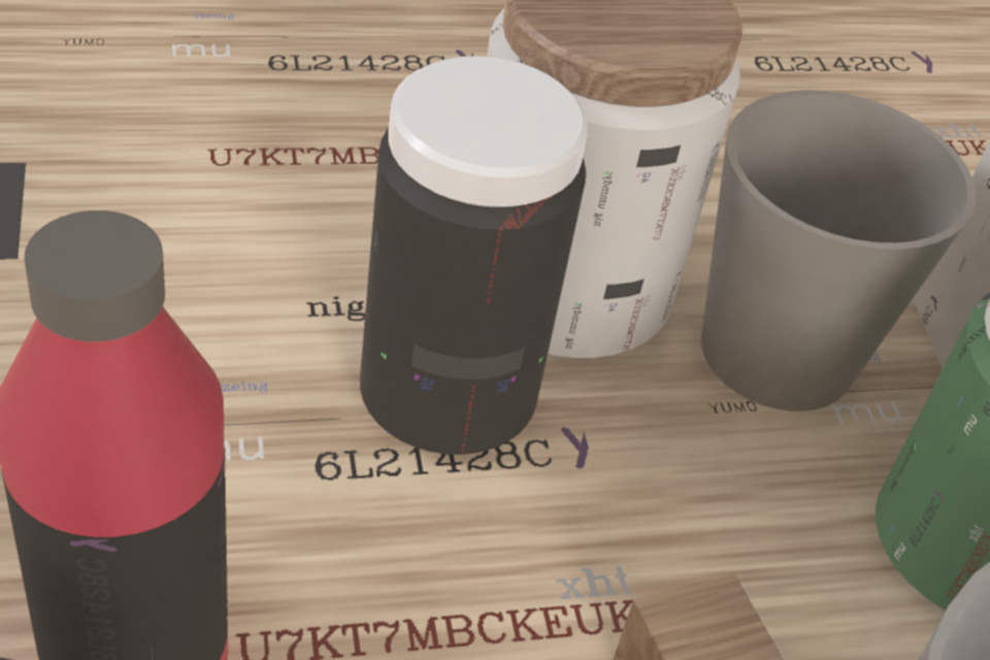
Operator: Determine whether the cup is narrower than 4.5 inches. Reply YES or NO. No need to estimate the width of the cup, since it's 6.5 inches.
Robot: NO.
